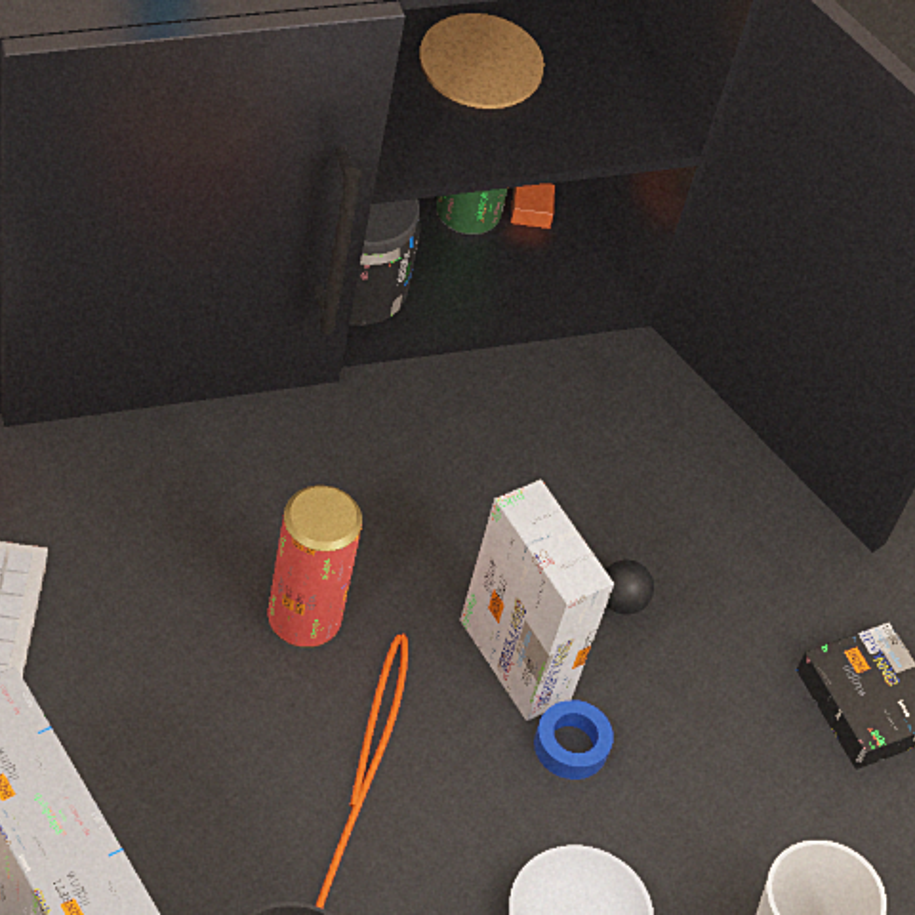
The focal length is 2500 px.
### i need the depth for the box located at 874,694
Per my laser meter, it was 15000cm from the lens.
It looks closer to 178cm, so I'd double-check that 15000cm.

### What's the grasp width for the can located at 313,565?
~5cm.

